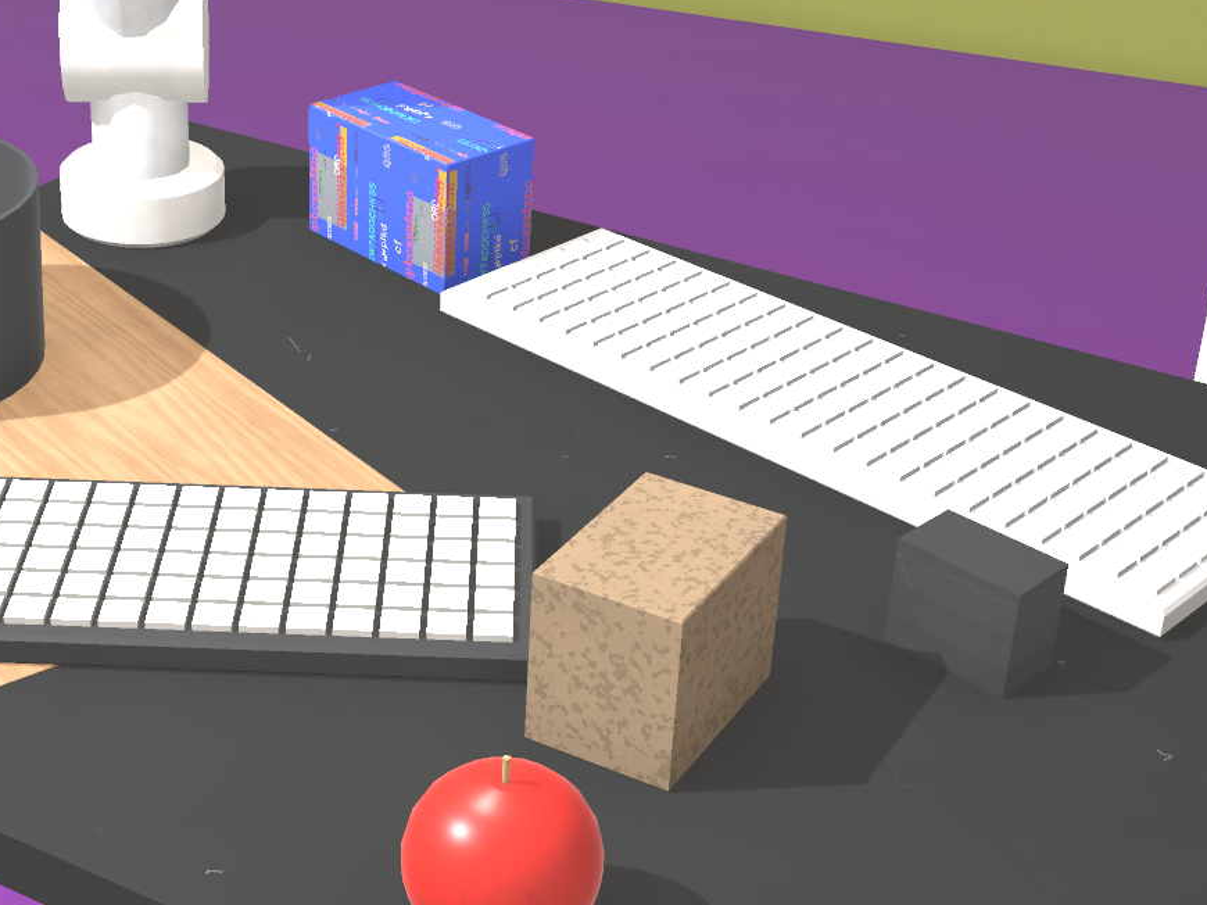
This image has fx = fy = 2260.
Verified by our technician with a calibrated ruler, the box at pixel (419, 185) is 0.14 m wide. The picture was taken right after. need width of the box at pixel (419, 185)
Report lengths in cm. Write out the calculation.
True span = 14.0 cm (given)
So the width is 14.0 cm.
